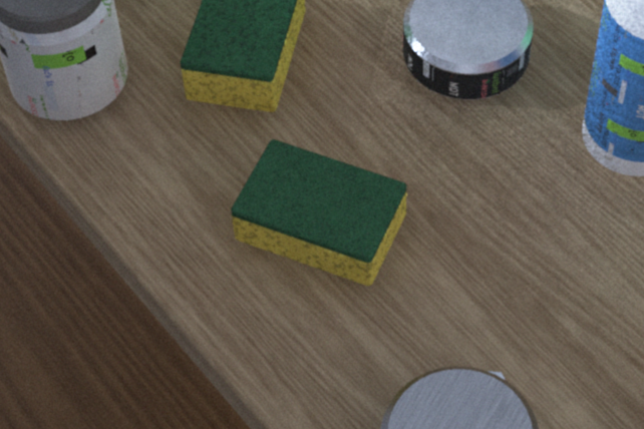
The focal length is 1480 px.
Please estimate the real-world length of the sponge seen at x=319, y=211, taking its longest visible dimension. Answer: 0.094 meters
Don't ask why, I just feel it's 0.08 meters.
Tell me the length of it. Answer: 0.094 meters
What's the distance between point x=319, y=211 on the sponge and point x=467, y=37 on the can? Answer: 0.162 meters
